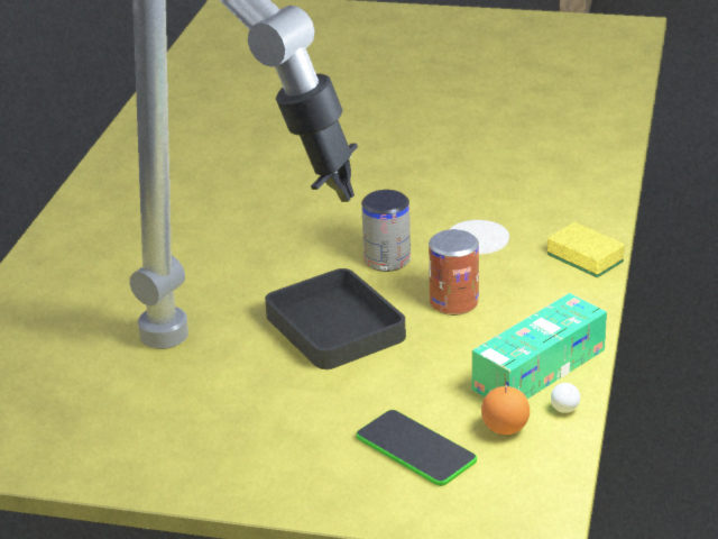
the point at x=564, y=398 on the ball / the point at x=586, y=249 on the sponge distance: 0.38 metres
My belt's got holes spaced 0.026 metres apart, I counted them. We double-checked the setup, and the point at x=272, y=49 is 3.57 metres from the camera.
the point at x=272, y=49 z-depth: 3.57 metres
